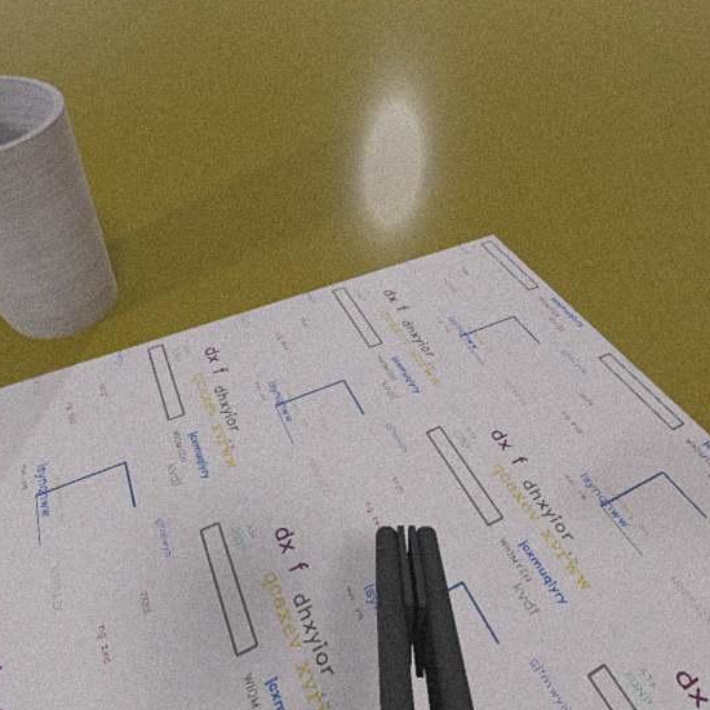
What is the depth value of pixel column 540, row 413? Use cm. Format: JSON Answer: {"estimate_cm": 20.2}
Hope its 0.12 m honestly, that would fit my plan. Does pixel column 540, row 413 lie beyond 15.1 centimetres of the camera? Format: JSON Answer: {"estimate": true}
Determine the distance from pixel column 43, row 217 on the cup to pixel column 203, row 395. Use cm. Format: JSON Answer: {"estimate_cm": 8.7}
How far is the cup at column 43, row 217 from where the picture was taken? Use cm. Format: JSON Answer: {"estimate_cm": 18}
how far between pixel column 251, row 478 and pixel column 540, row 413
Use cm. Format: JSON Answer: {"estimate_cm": 11.6}
